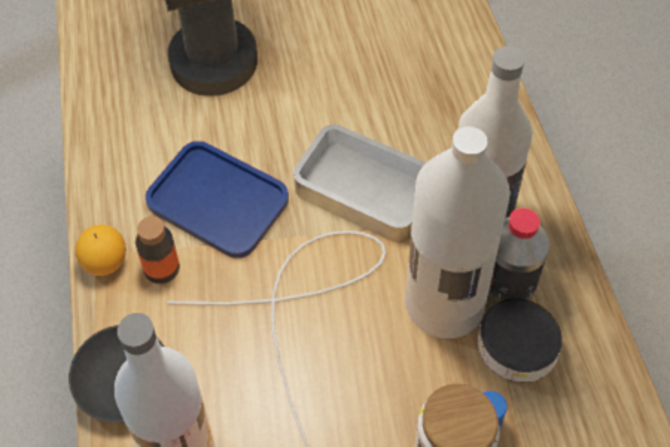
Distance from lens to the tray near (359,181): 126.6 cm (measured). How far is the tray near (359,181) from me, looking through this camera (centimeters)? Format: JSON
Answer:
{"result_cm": 126.6}
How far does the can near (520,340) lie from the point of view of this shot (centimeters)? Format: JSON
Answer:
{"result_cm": 108.2}
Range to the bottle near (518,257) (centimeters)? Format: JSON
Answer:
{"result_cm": 106.8}
